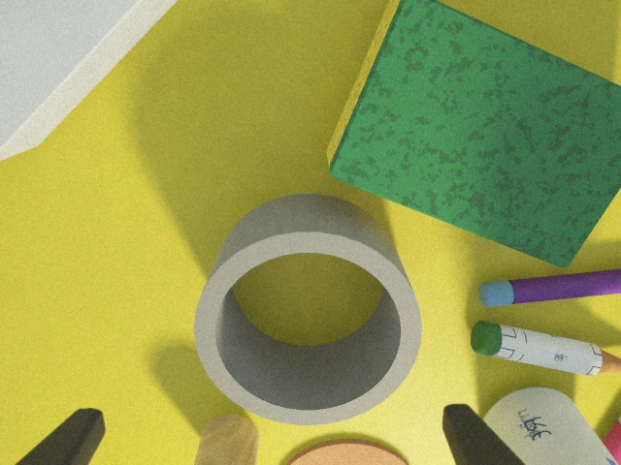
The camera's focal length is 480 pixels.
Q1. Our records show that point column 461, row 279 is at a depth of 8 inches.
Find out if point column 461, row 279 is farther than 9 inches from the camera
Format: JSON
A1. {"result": false}

